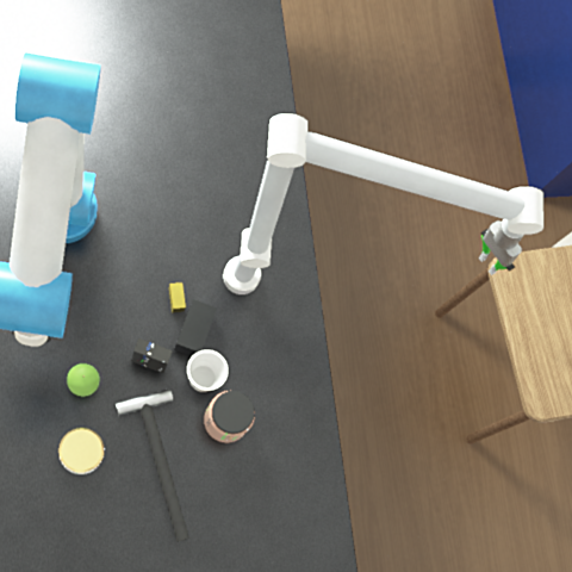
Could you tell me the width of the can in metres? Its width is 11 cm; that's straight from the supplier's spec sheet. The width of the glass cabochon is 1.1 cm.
0.11 meters

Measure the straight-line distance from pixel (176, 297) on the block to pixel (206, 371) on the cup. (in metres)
Around 0.22 meters

